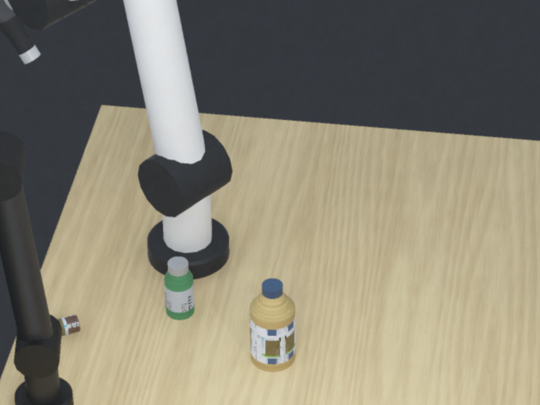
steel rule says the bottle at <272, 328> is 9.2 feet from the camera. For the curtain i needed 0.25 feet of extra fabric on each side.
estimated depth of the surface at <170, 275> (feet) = 9.5
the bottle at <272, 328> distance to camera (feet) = 9.2
